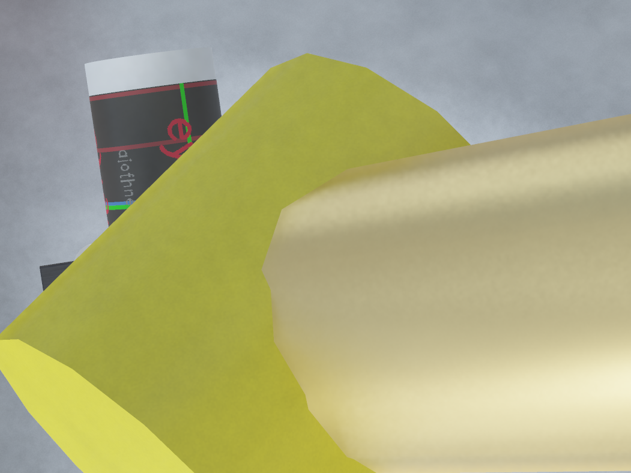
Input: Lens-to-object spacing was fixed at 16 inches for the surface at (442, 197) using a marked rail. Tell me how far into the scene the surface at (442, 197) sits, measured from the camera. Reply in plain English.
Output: It's 16 inches.
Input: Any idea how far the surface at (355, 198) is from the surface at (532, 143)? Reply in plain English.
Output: Straight line: 2.2 inches.
